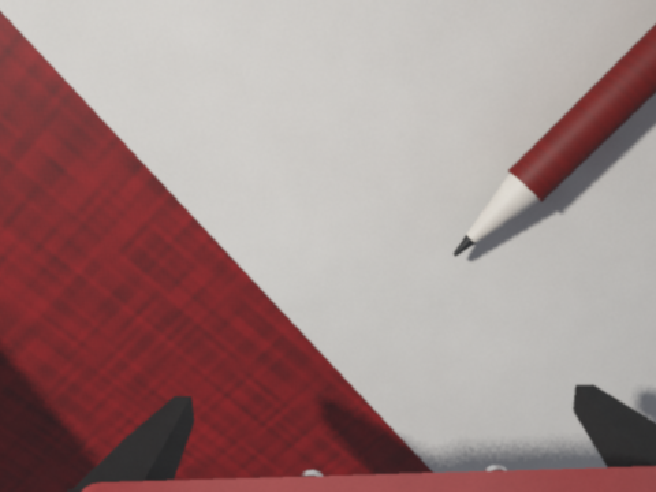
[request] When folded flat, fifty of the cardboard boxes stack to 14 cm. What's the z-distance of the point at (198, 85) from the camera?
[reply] 17 cm
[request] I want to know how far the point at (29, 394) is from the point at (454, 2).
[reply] 19 cm
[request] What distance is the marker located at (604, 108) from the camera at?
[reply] 15 cm
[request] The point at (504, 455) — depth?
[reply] 21 cm
